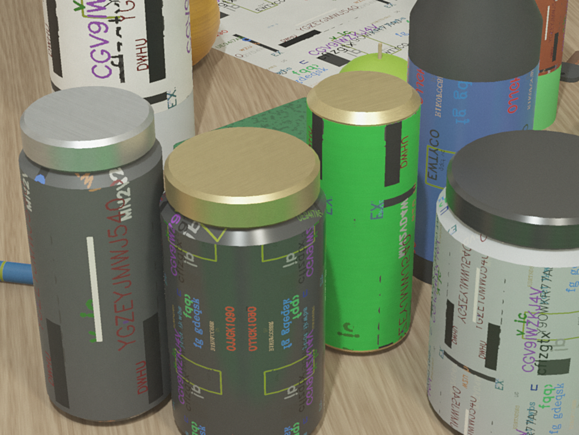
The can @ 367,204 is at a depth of 63 cm.
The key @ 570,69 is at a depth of 96 cm.
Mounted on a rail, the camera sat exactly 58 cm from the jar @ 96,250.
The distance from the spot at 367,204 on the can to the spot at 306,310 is 7.3 cm.
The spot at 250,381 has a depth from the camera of 58.5 cm.
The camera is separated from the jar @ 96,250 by 58 cm.
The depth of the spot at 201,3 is 93.2 cm.
